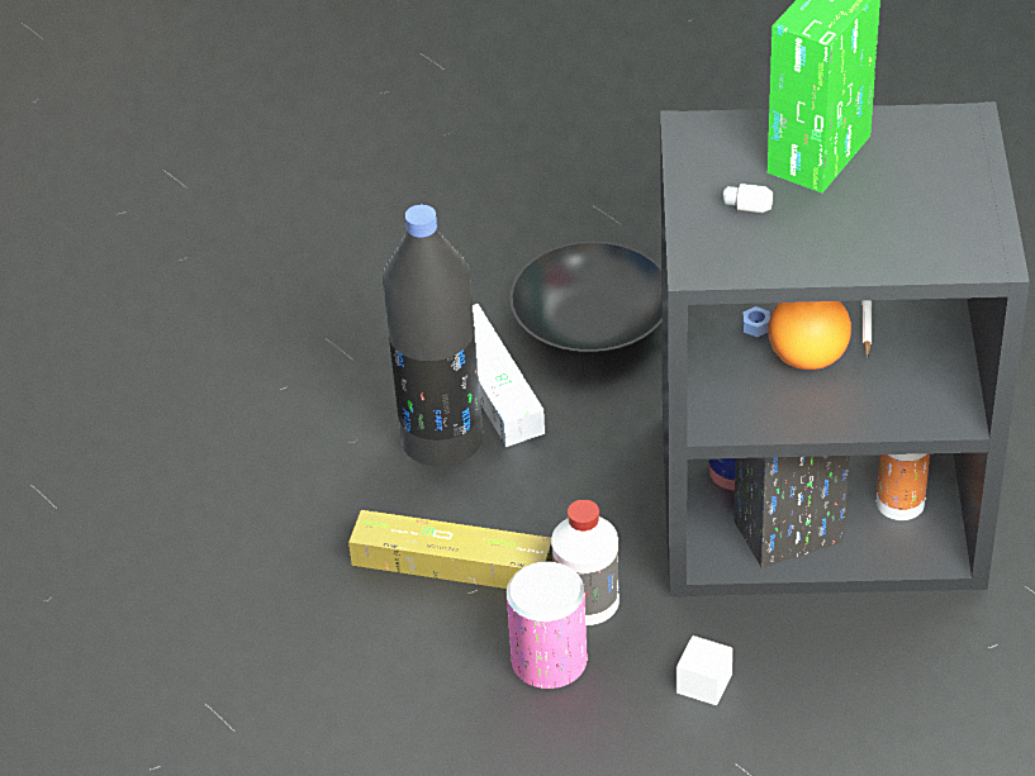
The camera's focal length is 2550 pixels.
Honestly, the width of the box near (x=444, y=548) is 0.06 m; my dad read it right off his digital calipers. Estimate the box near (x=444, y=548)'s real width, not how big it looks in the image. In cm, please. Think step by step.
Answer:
Physical size = 6.0 cm (given)
So the width is 6.0 cm.
